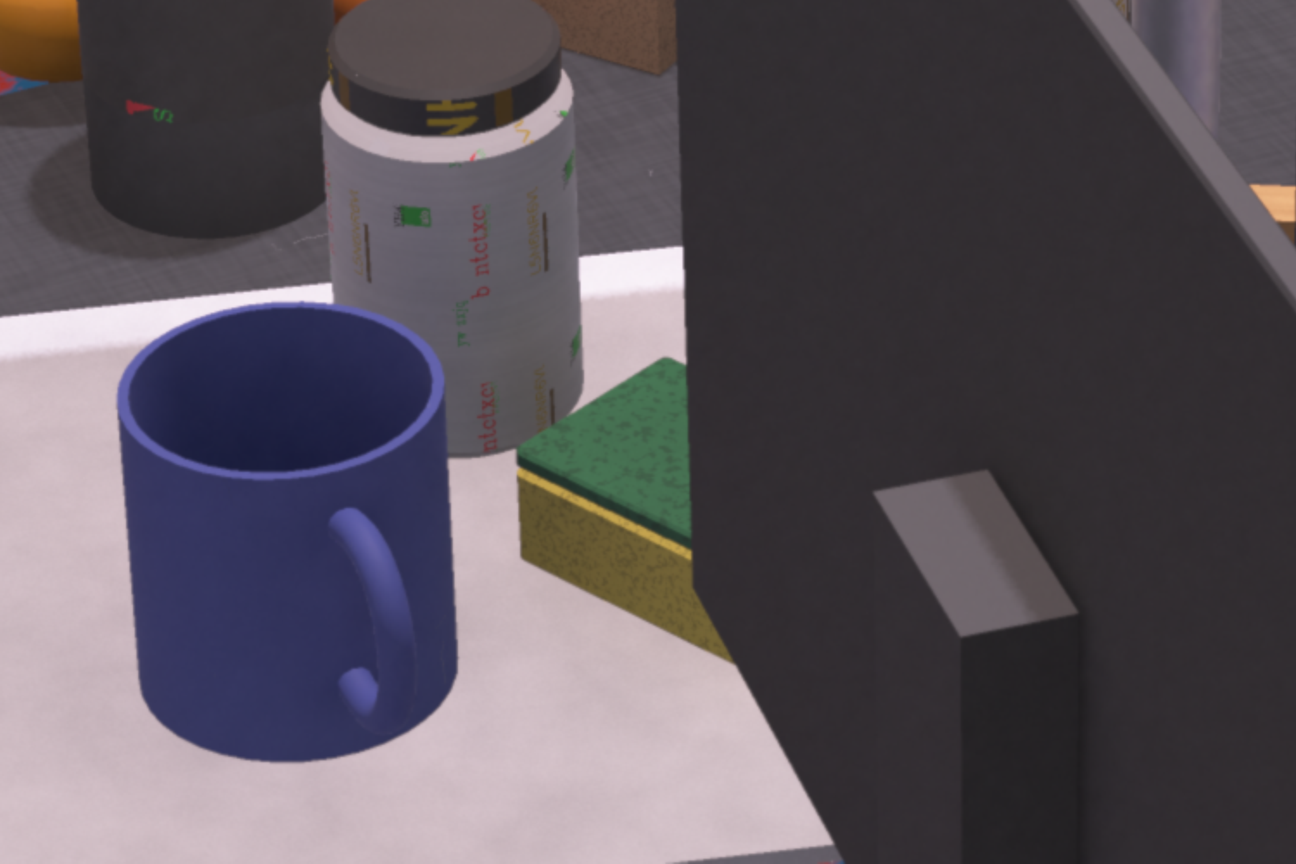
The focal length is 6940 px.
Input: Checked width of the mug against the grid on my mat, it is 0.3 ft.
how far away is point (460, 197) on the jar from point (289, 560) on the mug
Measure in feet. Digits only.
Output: 0.5
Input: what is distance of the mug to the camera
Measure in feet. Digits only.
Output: 6.4
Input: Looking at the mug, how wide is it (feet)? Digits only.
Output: 0.3
